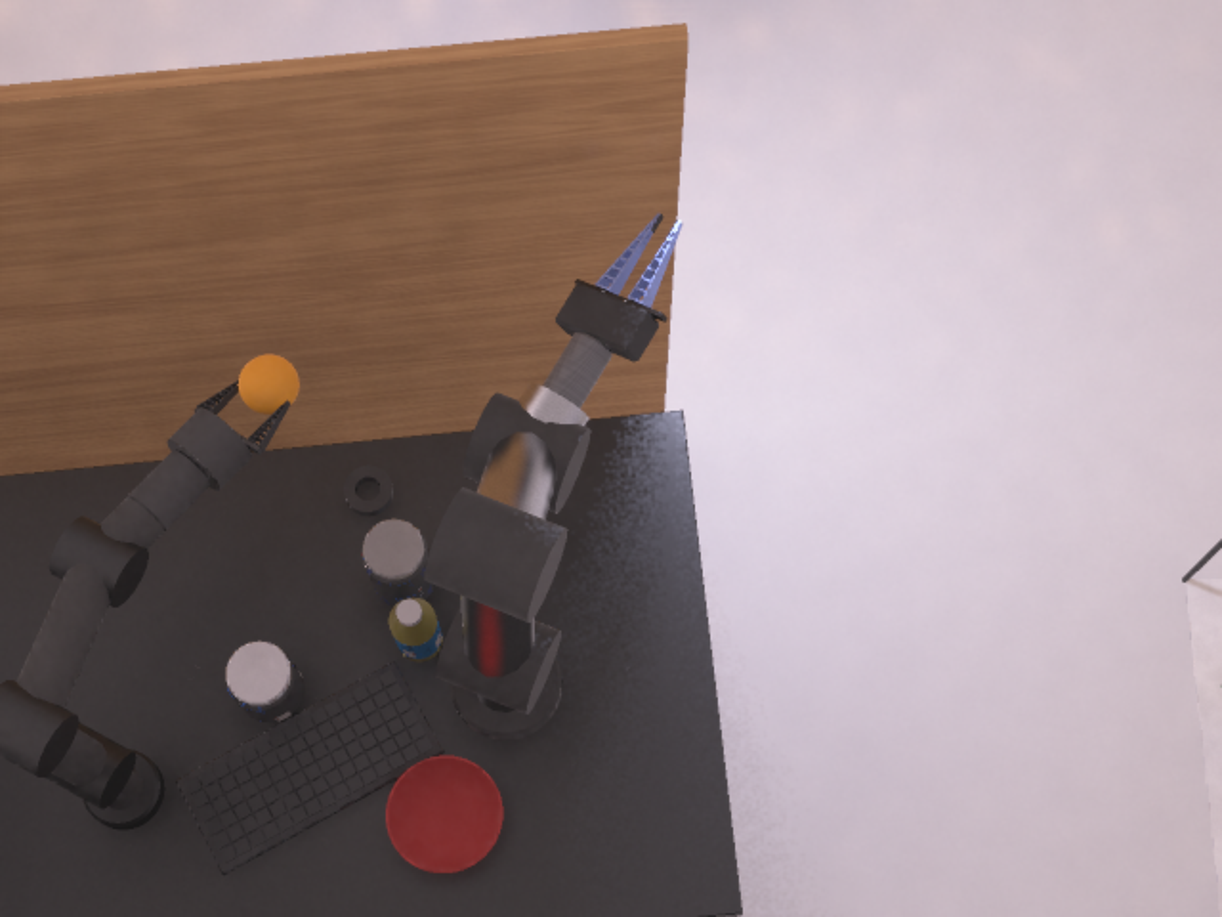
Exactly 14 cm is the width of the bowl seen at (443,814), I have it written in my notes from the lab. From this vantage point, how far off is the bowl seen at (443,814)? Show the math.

Physical size ≈ 14.0 cm, as given
Opposite edges: (403, 856), (485, 773)
Size in pixels = √((485 - 403)² + (856 - 773)²) = 117 px
Focal length ≈ 2080 px
Depth = focal length × physical size / size in pixels = 2080 × 14.0 / 117 = 248.9 cm
